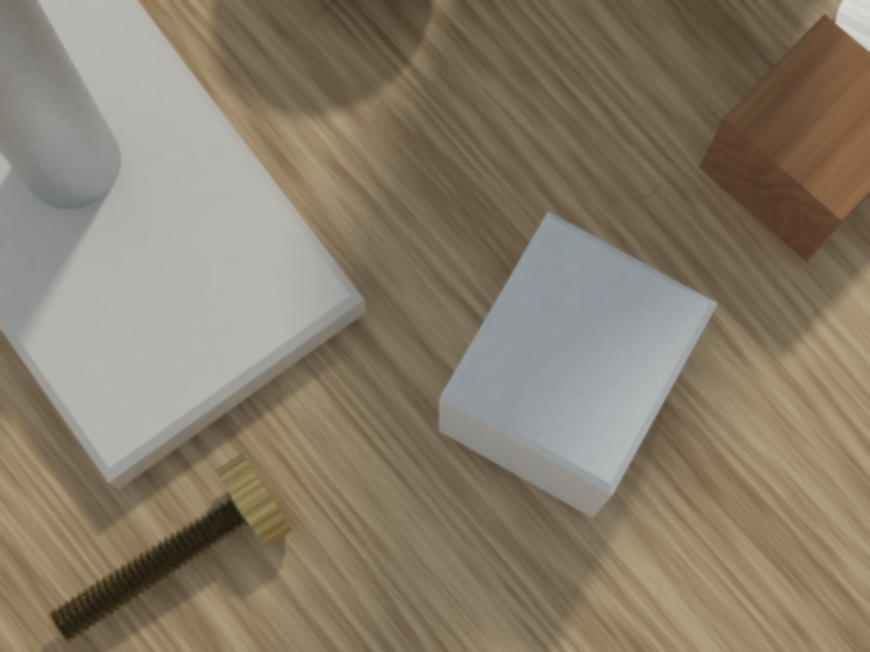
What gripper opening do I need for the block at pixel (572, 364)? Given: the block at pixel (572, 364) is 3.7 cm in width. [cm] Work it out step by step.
Real size = 3.7 cm (as stated)
There's nothing to calculate: the width is 3.7 cm.
